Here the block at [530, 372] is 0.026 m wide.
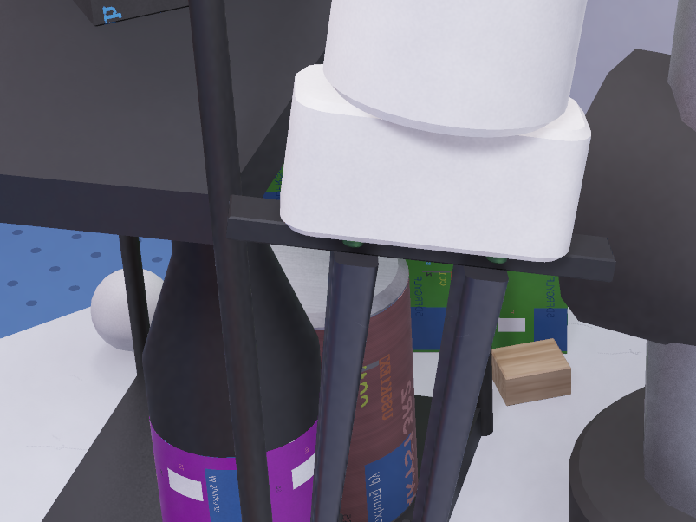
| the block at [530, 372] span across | 0.026 m. |
